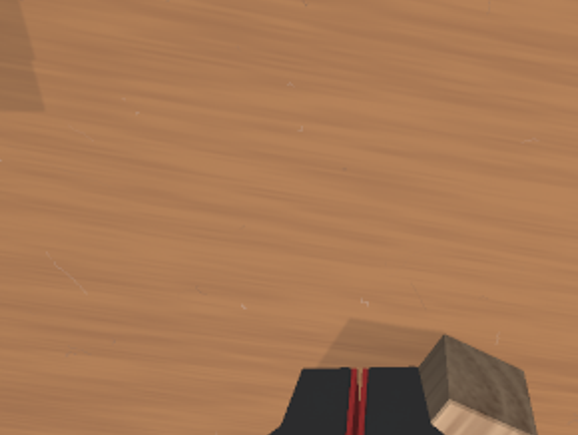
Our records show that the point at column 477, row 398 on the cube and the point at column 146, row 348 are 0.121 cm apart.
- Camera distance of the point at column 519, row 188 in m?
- ~0.224 m.
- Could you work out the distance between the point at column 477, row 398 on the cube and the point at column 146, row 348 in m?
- Roughly 0.121 m. The 0.121 cm figure must have the wrong number or unit.
